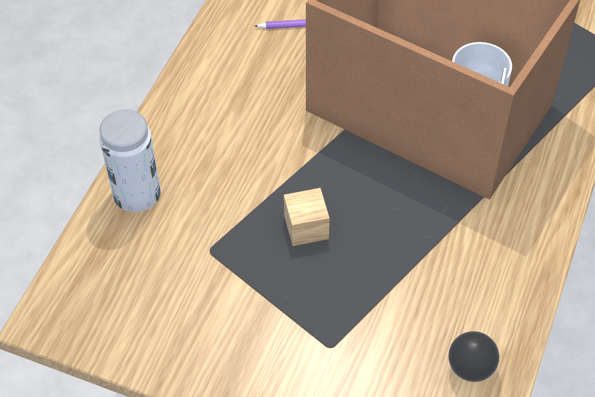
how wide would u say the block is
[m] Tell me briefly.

Probably around 0.06 meters.

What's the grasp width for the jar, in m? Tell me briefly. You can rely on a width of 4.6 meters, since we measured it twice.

4.6 meters can't be right. It looks like about 0.06 meters.

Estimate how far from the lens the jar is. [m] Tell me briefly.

1.46 meters from the camera.

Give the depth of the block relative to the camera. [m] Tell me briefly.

Approximately 1.49 meters.

